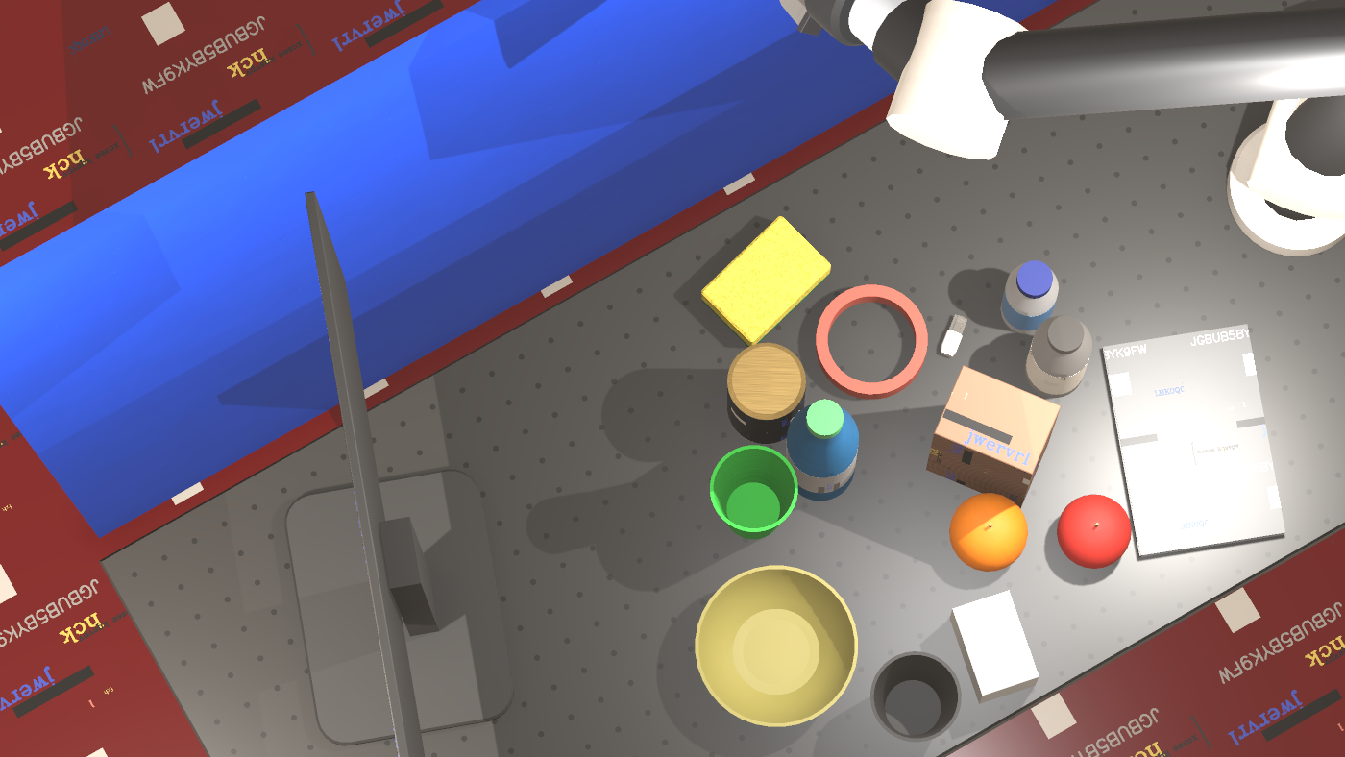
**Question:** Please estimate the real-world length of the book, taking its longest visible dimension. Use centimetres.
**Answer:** 18 cm

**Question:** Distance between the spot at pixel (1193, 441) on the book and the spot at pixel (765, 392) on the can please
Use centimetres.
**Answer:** 38 cm

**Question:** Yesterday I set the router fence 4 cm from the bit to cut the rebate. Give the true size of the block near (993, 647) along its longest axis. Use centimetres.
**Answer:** 8 cm

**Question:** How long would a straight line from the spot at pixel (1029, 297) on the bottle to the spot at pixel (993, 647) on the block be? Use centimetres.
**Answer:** 30 cm

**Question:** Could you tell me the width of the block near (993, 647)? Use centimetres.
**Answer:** 6 cm

